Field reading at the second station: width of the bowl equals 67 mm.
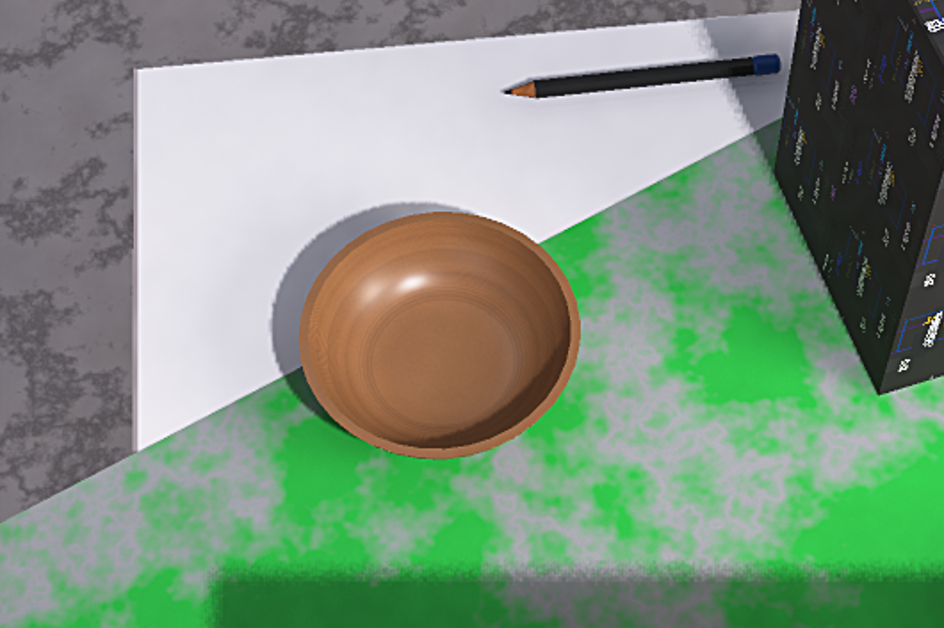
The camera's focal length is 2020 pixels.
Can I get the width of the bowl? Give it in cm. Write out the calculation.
Physical span = 6.7 cm (from the question)
There's nothing to calculate: the width is 6.7 cm.
